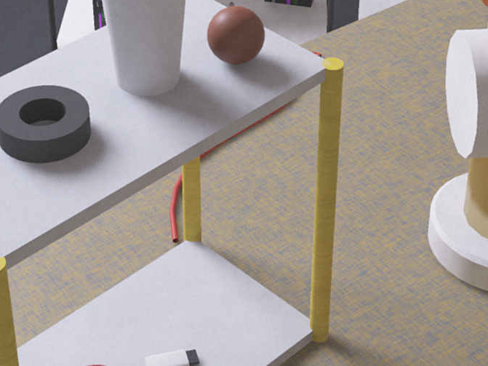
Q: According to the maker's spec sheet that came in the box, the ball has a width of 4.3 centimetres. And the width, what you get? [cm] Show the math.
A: Physical size = 4.3 cm (given)
No estimate is needed, so the answer is 4.3 cm.
